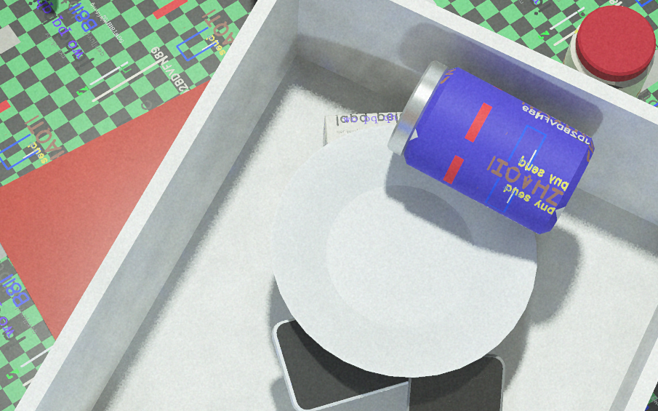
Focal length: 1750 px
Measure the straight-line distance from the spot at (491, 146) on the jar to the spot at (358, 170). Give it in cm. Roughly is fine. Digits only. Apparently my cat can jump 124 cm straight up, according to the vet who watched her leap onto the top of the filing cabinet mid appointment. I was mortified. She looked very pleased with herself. 13
